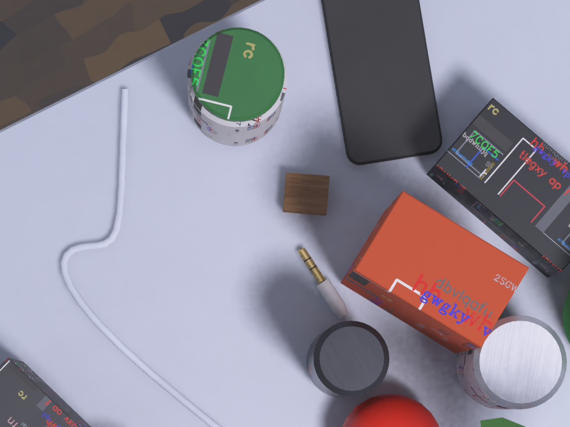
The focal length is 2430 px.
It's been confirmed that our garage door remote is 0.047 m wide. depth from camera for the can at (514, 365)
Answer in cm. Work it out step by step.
Actual span ≈ 6.1 cm
Edges: (488, 335), (544, 402)
Apparent span = √((544 - 488)² + (402 - 335)²) = 87 px
Depth = focal length · actual span / apparent span = 2430 · 6.1 / 87 = 170.4 cm
